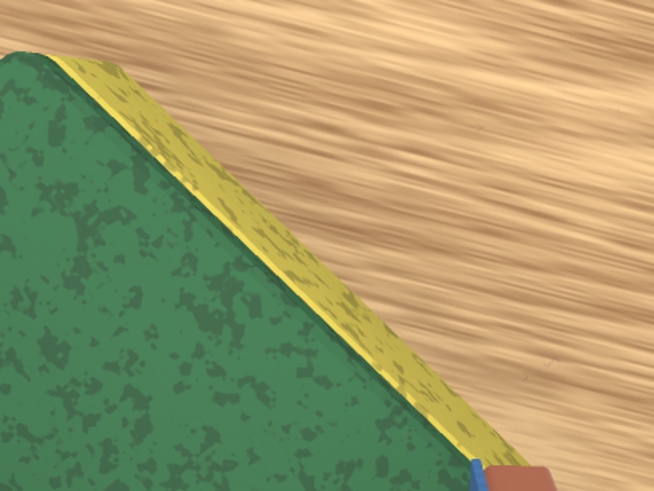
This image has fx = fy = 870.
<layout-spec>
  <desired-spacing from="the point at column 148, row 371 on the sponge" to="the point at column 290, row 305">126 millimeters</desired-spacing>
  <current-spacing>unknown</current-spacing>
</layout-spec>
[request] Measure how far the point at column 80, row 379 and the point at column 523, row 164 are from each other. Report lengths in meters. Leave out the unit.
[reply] 0.07
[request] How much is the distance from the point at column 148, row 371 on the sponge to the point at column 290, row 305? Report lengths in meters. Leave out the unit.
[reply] 0.019
